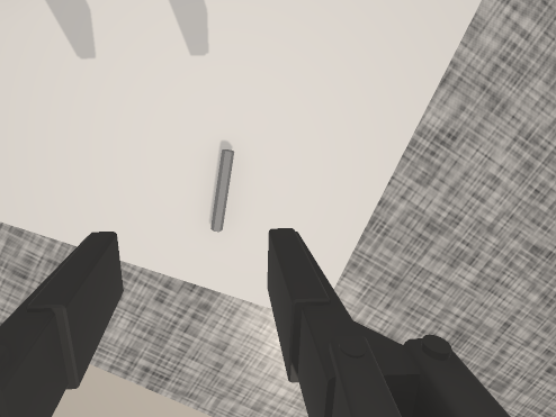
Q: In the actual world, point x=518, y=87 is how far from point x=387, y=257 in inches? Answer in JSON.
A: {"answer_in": 5.3}
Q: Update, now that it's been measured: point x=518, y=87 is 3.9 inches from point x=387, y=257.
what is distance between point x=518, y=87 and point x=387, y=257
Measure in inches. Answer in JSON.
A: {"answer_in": 3.9}
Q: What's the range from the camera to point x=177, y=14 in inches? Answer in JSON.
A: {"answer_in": 5}
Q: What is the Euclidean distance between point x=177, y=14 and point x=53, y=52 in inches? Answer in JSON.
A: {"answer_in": 2.1}
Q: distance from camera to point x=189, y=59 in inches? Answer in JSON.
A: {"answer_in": 5.3}
